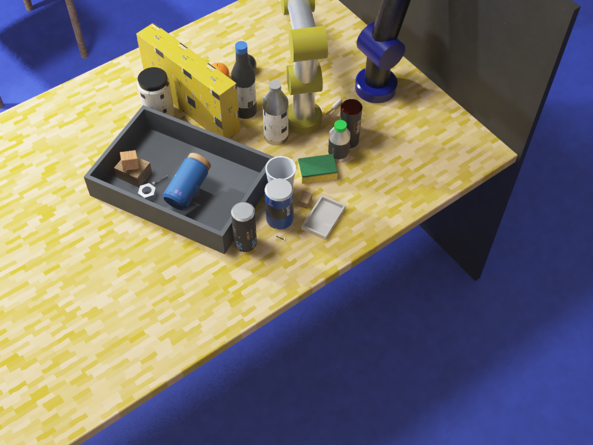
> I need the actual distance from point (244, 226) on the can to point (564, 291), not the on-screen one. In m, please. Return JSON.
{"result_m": 1.24}
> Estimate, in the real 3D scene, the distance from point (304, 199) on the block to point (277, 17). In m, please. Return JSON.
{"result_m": 0.68}
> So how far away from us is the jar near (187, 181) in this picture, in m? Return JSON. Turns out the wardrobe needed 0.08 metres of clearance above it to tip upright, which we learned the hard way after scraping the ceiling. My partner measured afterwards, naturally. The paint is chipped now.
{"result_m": 1.9}
